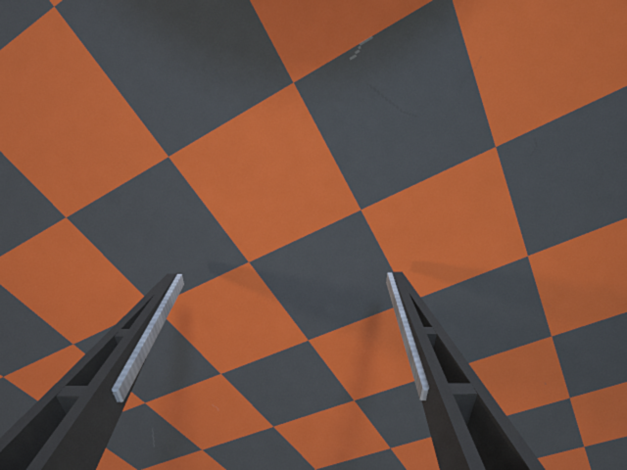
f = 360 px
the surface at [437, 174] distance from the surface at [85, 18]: 0.101m.
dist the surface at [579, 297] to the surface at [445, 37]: 0.104m.
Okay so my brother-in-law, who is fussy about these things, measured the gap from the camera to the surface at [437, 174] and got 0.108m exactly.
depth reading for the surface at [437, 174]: 0.108m.
